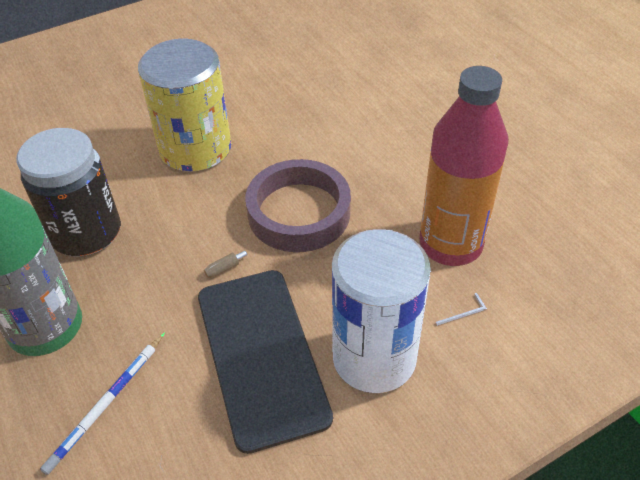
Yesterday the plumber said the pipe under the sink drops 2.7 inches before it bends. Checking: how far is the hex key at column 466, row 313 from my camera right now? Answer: Looks like 23.4 inches.
